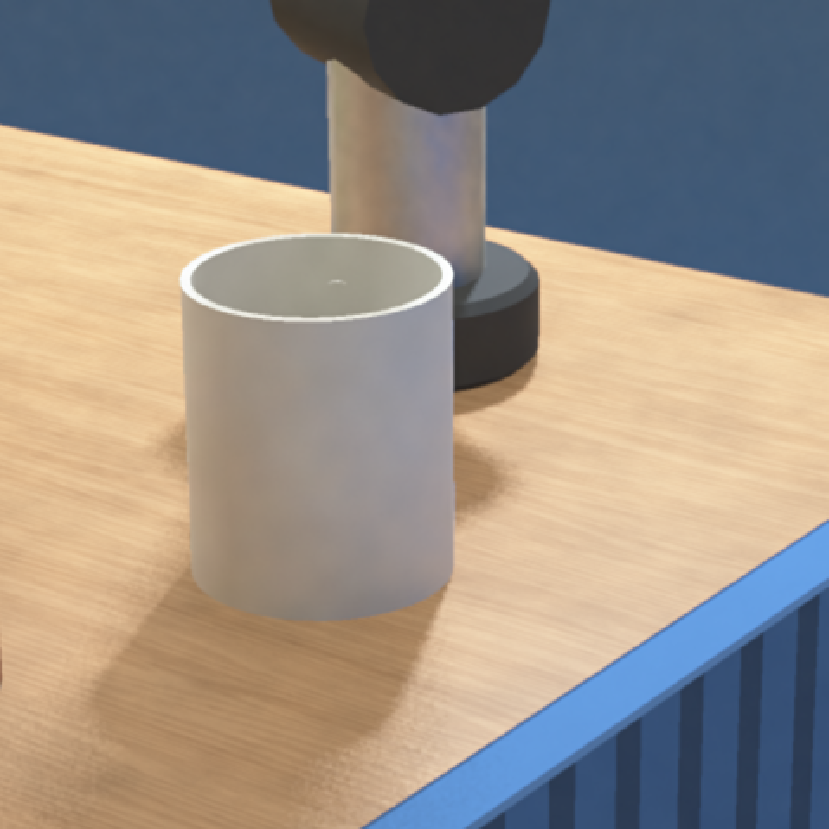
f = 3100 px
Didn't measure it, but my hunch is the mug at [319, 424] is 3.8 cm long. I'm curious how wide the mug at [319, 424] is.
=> Roughly 8.5 cm
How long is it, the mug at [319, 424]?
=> Roughly 13.2 cm
